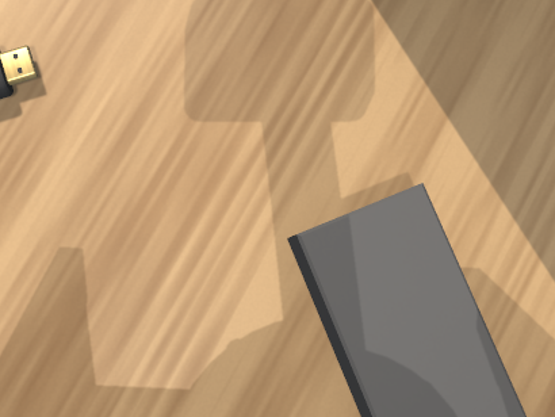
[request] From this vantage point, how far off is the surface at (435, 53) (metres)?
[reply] 0.161
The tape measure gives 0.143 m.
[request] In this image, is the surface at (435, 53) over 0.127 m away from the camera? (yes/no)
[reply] yes
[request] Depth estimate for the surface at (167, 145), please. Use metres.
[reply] 0.134
